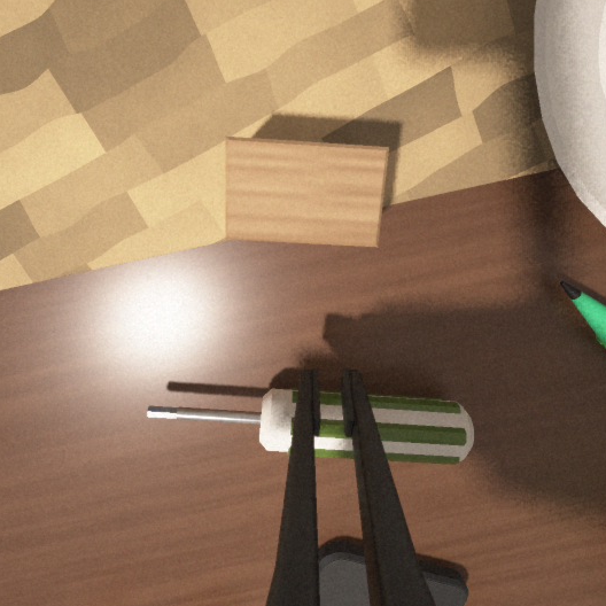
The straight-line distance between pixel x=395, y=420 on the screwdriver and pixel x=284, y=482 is 6 centimetres.
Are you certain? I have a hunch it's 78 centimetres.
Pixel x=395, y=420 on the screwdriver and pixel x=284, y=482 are 6 centimetres apart.
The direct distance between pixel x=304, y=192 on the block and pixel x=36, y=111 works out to 9 centimetres.
